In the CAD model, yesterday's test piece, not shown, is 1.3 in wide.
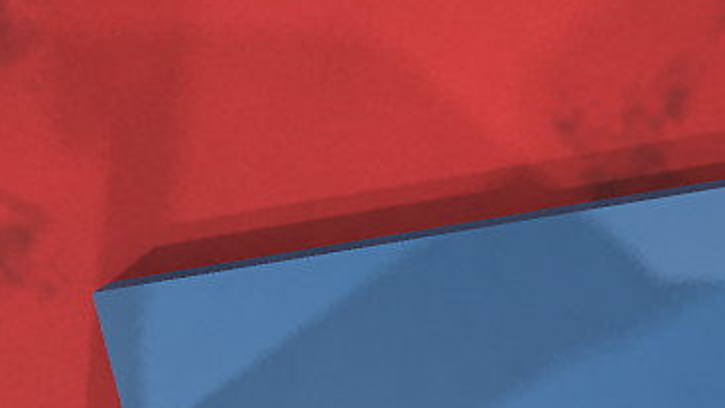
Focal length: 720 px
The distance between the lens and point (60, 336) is 4.2 in.
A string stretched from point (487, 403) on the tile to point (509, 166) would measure 1.3 in.
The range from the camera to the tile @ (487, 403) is 3.8 in.
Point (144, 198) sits 4 in from the camera.
